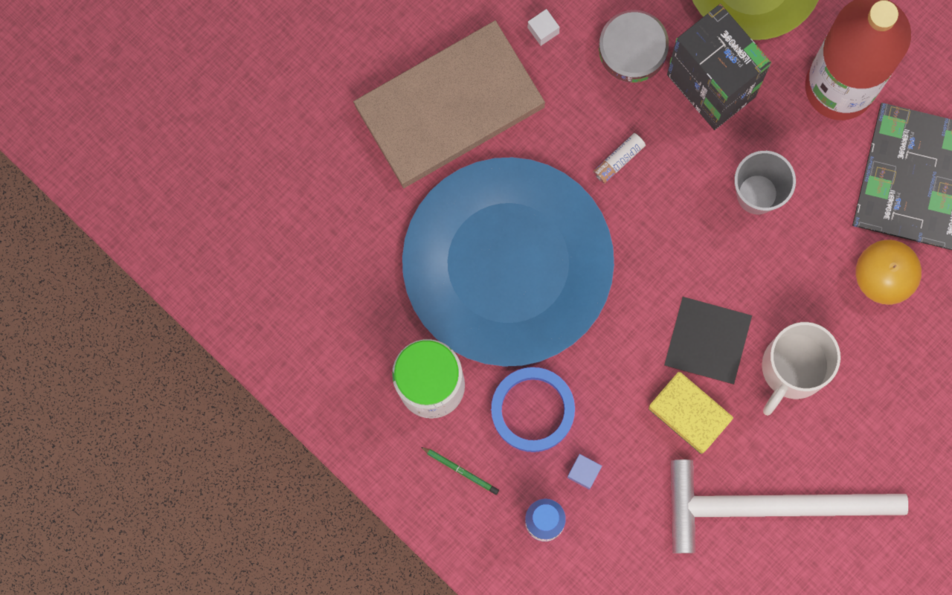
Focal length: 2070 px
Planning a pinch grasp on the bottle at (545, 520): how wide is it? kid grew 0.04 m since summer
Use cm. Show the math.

Distance from the camera ≈ 238.8 cm
Opposite edges: (525, 520), (565, 520)
Size in the image = 565 - 525 = 40 px
Actual size = distance from the camera * size in the image / focal length = 238.8 * 40 / 2070 = 4.6 cm
